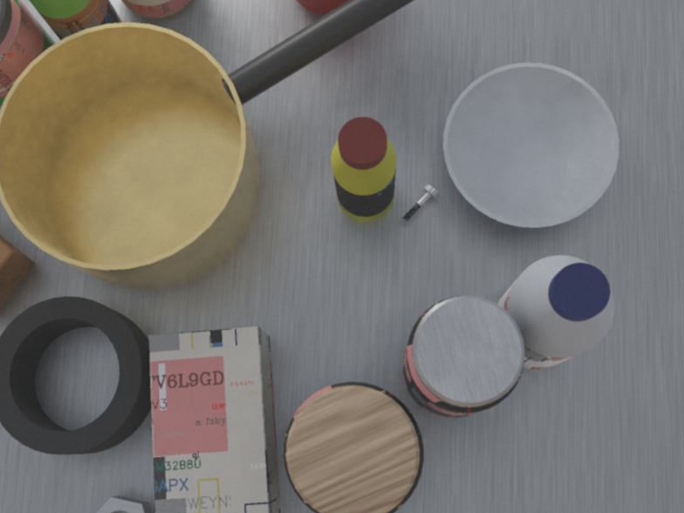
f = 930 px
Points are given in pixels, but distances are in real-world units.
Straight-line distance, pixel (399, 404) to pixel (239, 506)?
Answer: About 12.2 centimetres
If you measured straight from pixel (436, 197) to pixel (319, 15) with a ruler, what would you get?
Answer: About 17.2 centimetres
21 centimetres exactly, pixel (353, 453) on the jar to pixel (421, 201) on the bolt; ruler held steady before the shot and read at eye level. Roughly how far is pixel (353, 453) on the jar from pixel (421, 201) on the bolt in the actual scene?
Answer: 21 centimetres
